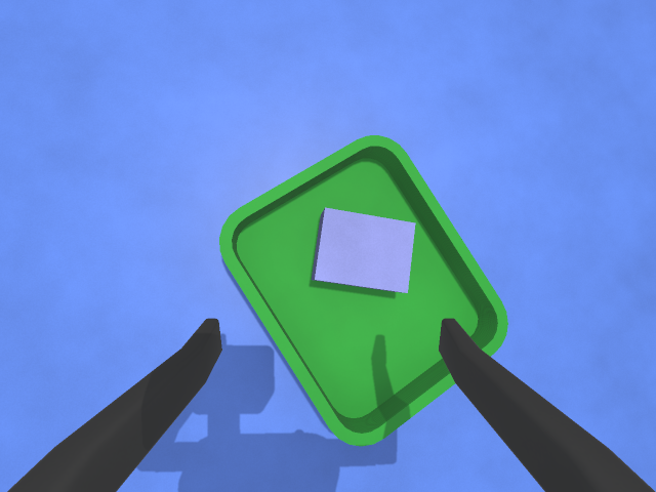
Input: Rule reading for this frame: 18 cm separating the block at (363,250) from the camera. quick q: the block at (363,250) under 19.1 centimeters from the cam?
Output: yes
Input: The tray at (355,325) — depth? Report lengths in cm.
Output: about 19.5 centimeters
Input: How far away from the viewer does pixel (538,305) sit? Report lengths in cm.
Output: about 21.5 centimeters
